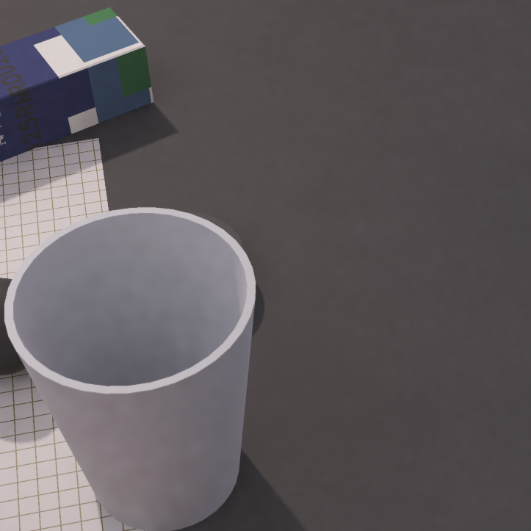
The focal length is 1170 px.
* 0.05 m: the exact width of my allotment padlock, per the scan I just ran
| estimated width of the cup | 0.08 m |
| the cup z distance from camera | 0.47 m |
